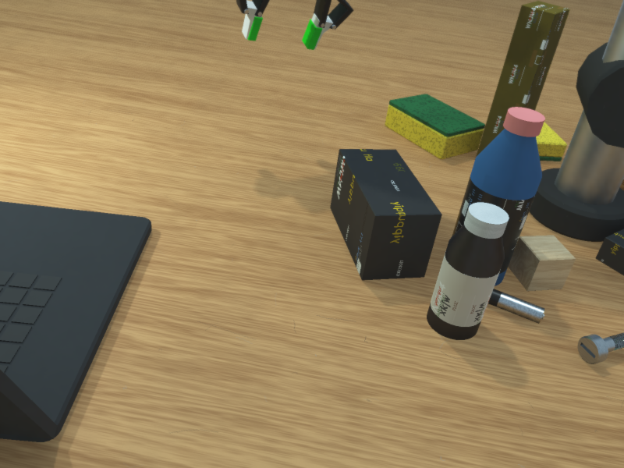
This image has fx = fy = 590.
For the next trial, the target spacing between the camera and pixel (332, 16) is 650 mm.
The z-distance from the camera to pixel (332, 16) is 660 mm.
